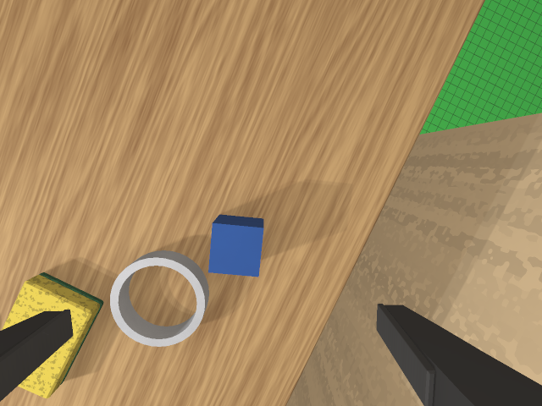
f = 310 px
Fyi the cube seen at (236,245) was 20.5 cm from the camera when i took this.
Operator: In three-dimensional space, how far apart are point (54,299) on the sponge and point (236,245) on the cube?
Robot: 14.1 cm
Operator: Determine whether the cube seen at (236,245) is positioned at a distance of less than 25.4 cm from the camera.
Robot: yep
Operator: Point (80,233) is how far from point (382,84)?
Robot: 25.4 cm
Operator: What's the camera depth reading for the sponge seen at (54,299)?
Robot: 22.2 cm
